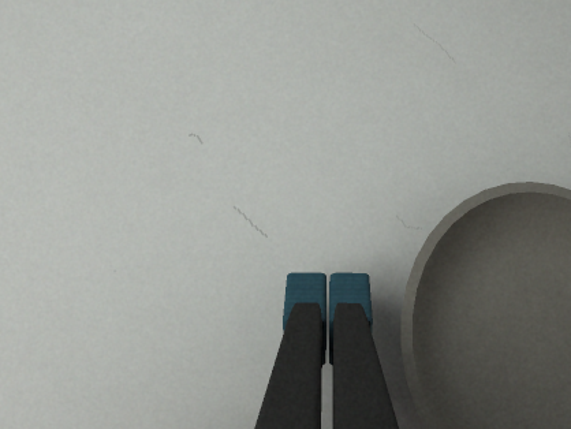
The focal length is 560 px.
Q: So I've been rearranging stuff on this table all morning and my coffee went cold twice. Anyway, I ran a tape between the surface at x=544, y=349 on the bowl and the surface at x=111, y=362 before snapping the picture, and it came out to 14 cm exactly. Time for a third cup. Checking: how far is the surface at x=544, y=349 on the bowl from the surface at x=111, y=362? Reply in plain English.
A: The straight-line distance between the surface at x=544, y=349 on the bowl and the surface at x=111, y=362 is 14 cm.
